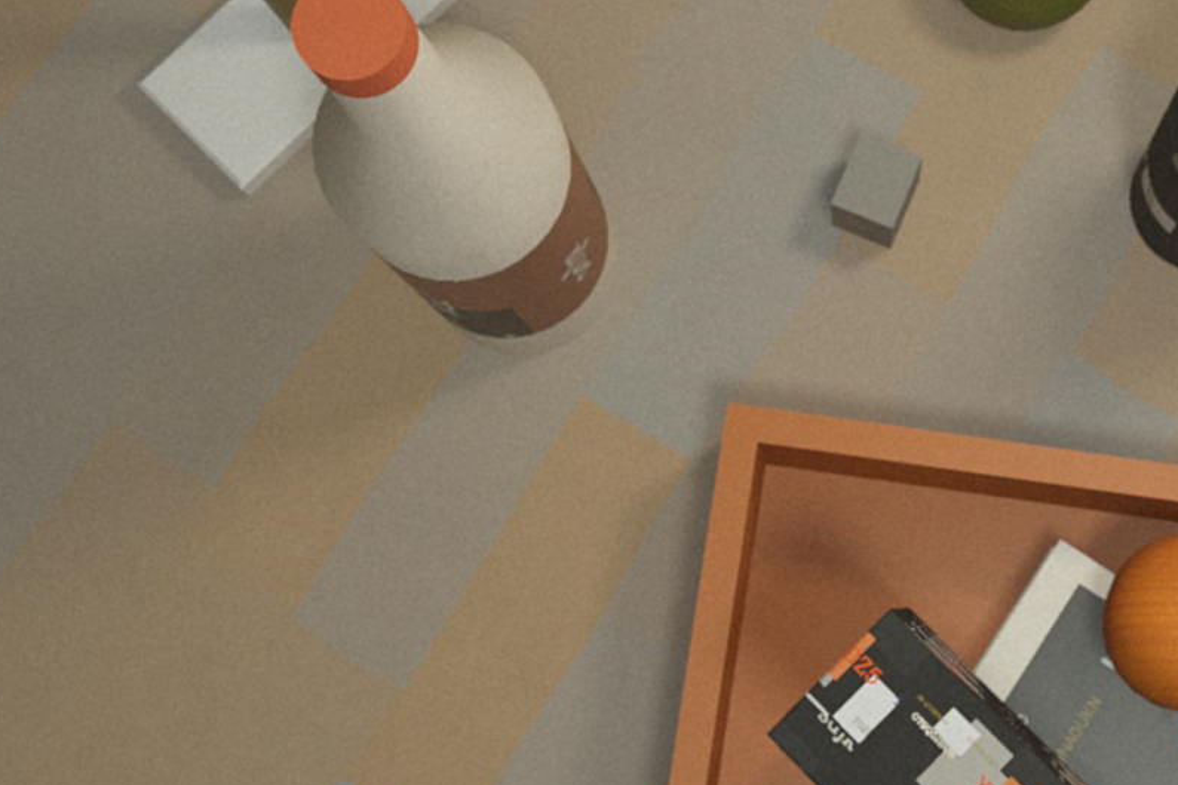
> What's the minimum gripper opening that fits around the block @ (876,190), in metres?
0.027 m
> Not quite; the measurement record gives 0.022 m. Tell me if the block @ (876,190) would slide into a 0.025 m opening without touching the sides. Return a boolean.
true
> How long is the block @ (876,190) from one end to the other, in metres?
0.031 m
